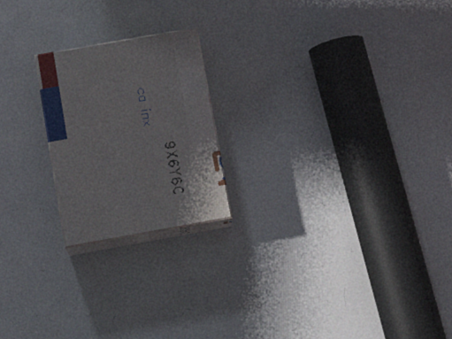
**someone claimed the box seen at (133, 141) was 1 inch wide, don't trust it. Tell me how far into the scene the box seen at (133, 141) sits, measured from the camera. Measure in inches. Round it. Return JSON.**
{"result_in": 24}

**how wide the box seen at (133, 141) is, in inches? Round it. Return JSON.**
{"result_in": 3}

